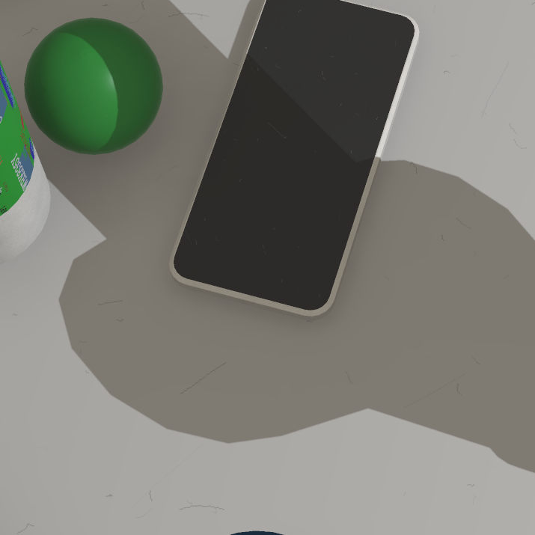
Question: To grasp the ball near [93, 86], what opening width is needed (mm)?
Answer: Somewhere near 56 mm.

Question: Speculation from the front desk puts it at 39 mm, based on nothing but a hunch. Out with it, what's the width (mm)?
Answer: I'd say 56 mm.

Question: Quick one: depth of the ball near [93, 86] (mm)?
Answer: I'd estimate 844 mm.

